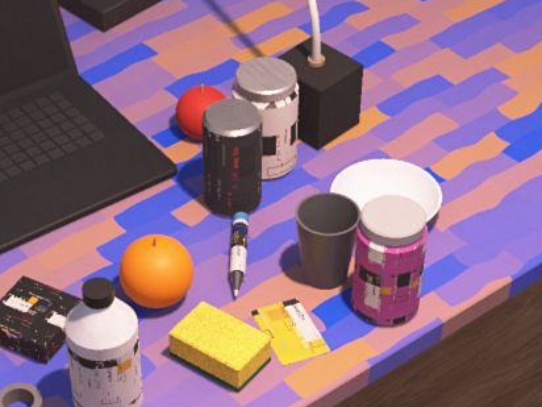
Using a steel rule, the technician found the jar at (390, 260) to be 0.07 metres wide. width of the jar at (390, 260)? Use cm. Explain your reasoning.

Actual span ≈ 7.0 cm (as stated)
Answer: 7.0 cm
